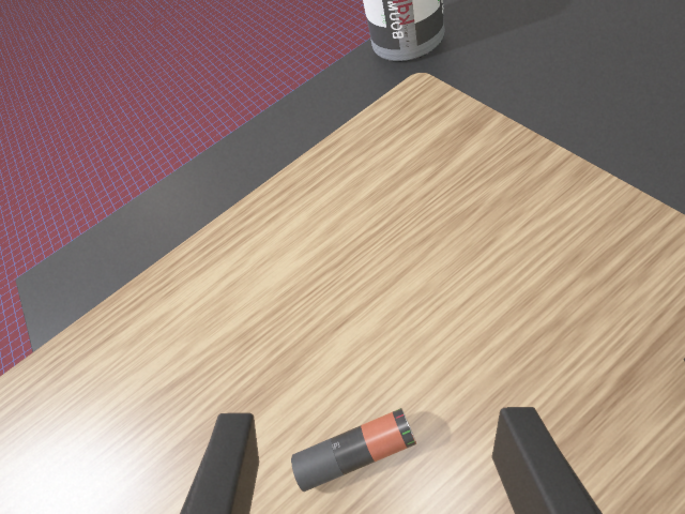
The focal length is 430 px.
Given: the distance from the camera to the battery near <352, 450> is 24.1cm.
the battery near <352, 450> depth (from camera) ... 24.1cm.
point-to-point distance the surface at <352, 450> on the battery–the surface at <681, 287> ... 22cm.
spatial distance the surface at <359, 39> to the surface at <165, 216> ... 163.1cm.
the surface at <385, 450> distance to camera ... 24cm.
